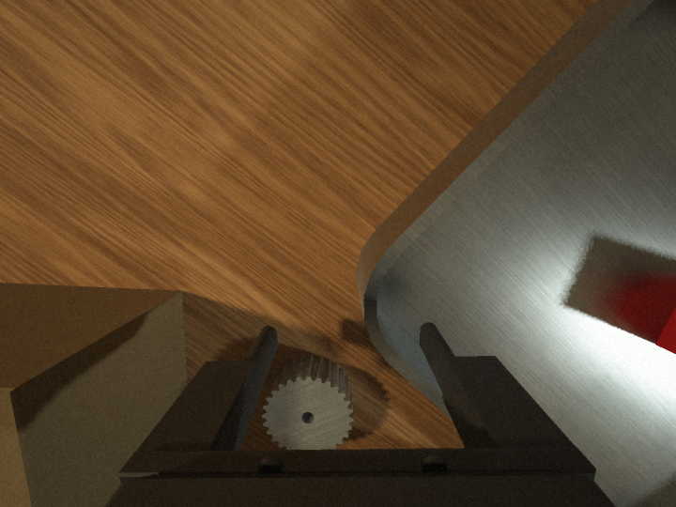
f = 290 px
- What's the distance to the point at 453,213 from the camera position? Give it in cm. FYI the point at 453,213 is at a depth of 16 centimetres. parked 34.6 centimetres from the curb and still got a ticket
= 16
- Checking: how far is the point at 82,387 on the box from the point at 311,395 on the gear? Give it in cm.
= 10.1
